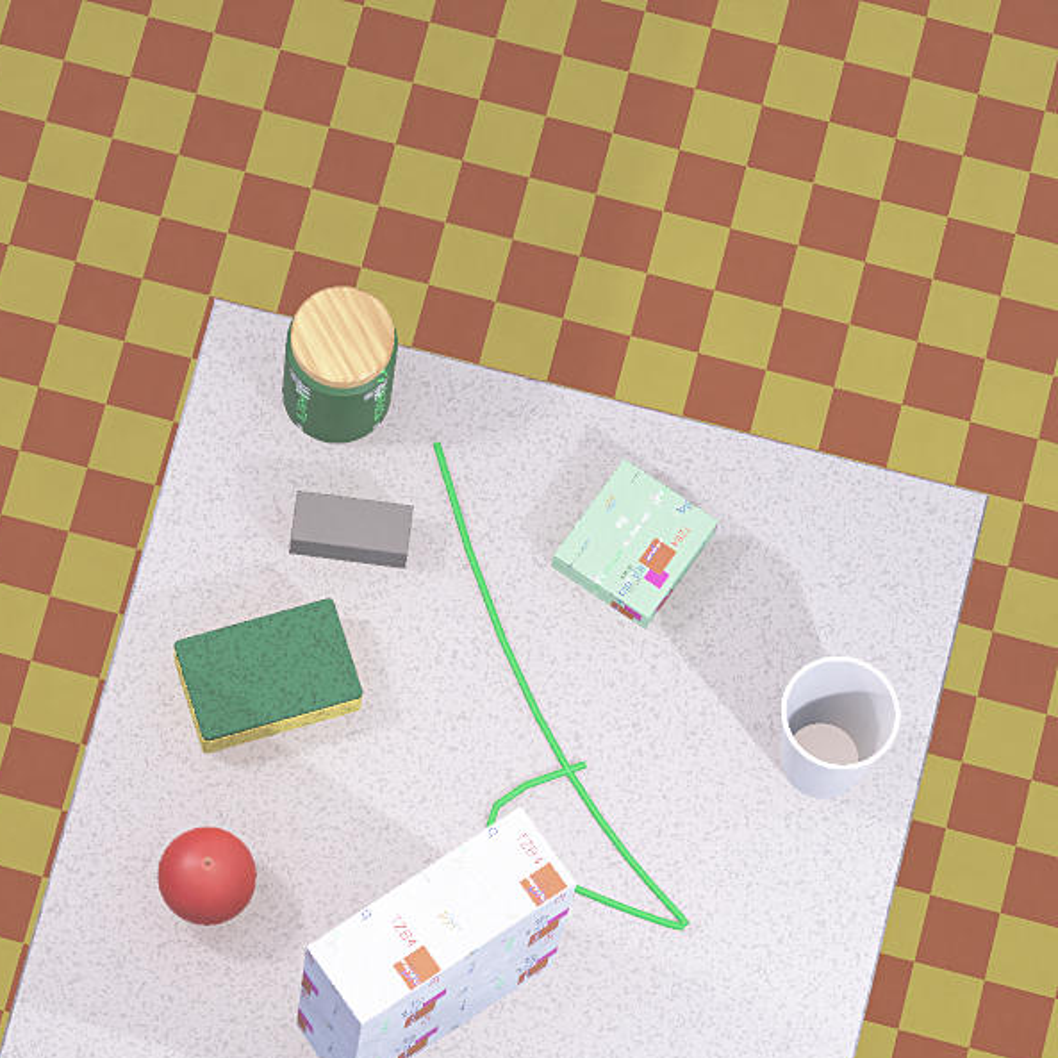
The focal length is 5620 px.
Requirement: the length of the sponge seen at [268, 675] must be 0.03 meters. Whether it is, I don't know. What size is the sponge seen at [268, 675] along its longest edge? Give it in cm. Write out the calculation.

Distance ≈ 377.9 cm
Opposite edges: (186, 698), (349, 652)
Span in pixels = √((349 - 186)² + (698 - 652)²) = 169 px
Actual span = distance · span in pixels / focal length = 377.9 · 169 / 5620 = 11.4 cm
